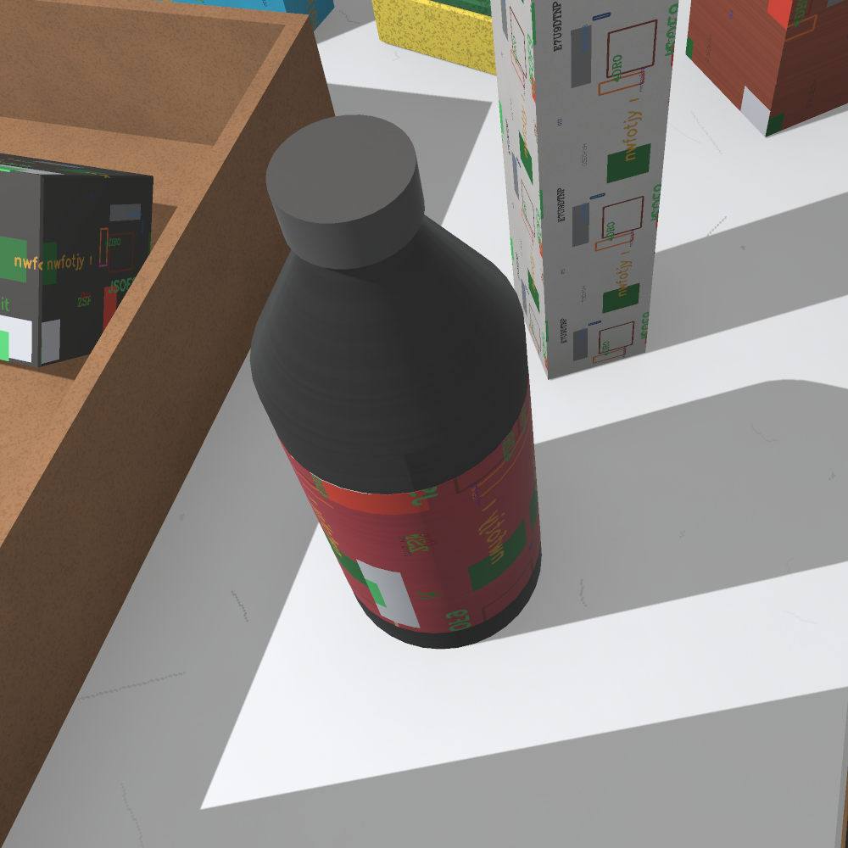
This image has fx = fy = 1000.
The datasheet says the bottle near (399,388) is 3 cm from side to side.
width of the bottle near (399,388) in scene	3 cm
